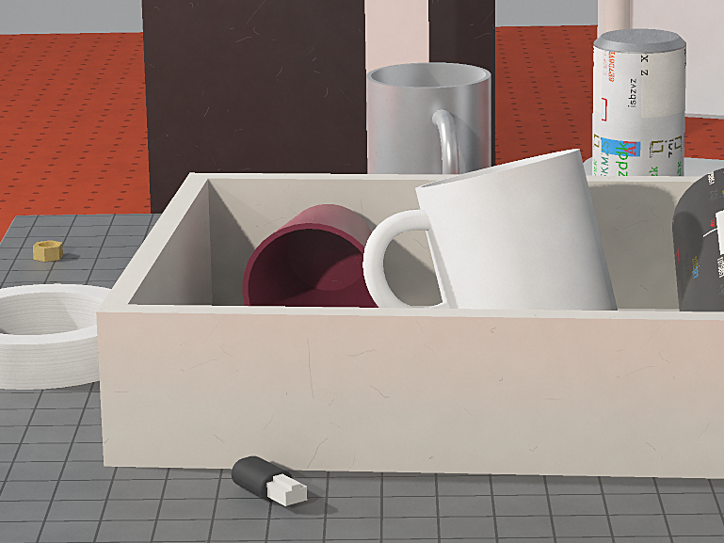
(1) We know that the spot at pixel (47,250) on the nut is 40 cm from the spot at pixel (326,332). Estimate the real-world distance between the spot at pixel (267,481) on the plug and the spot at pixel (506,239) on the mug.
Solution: about 17.6 cm
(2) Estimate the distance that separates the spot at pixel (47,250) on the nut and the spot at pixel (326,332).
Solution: 40 cm
